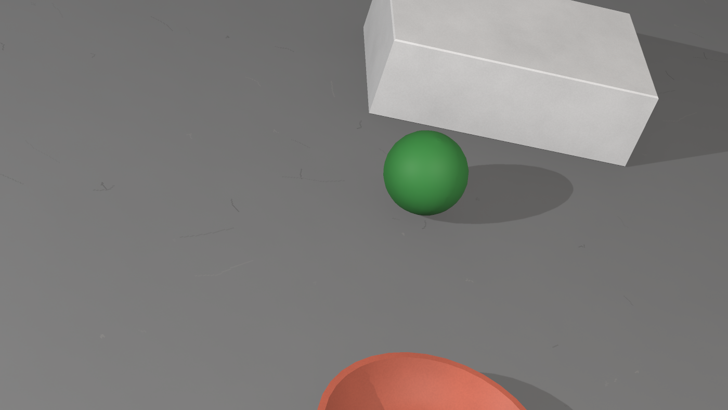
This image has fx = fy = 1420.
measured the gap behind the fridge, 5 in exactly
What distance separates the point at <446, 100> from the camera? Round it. 30 in
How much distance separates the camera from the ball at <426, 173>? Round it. 27 in
